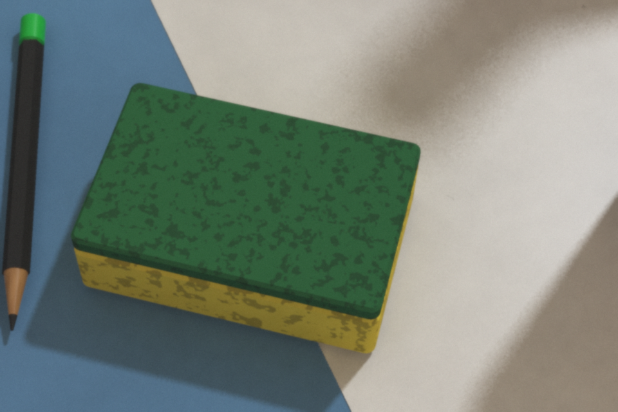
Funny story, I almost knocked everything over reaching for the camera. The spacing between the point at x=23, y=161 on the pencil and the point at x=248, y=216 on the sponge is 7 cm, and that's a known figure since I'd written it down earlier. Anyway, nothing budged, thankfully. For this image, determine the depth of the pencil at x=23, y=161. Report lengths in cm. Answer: 35 cm.
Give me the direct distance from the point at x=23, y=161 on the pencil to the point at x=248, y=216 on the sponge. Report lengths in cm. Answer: 7 cm.
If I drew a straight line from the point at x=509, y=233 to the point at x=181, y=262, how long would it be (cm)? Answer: 9 cm.
